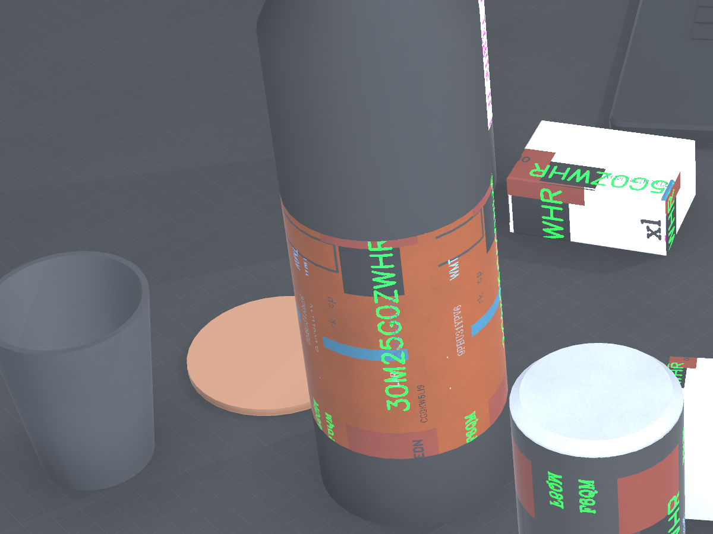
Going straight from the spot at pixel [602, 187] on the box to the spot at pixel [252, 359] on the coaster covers 19.8 cm.
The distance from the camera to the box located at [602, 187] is 106 cm.
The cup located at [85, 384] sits 91.8 cm from the camera.
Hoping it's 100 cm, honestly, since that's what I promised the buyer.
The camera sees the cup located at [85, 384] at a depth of 91.8 cm.
